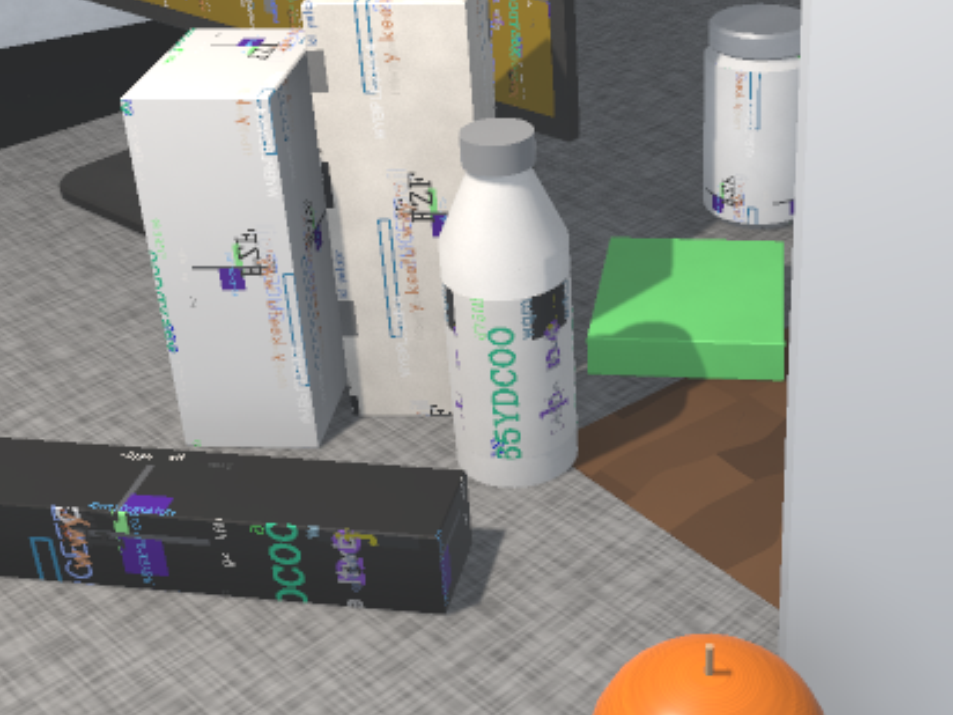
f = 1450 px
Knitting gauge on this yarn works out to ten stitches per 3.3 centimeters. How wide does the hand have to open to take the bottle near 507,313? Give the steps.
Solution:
Depth ≈ 59.0 cm
Edges: (444, 307), (569, 298)
Apparent span = √((569 - 444)² + (307 - 298)²) = 125 px
True span = depth · apparent span / focal length = 59.0 · 125 / 1450 = 5.1 cm
